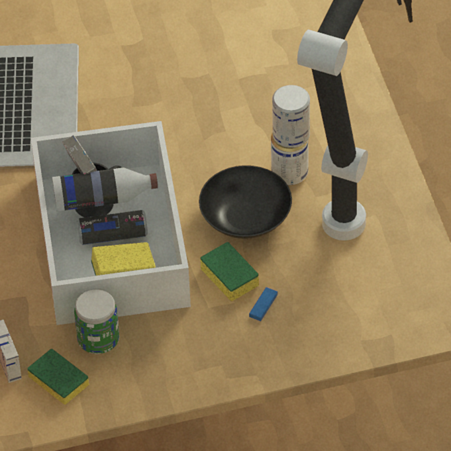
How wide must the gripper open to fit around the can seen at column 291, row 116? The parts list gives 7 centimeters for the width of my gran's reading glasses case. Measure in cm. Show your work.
Distance ≈ 521.9 cm
Edge pixels: (272, 116), (309, 116)
Span in pixels = 309 - 272 = 37 px
Focal length ≈ 2670 px
Actual span = distance * span in pixels / focal length = 521.9 * 37 / 2670 = 7.2 cm
